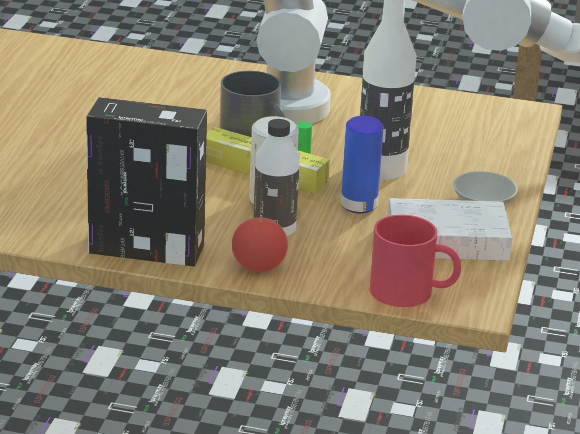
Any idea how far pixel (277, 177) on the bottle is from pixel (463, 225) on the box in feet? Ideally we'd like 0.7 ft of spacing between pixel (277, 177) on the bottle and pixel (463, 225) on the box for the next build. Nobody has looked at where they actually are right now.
about 0.9 ft
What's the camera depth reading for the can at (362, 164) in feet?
about 8.1 ft
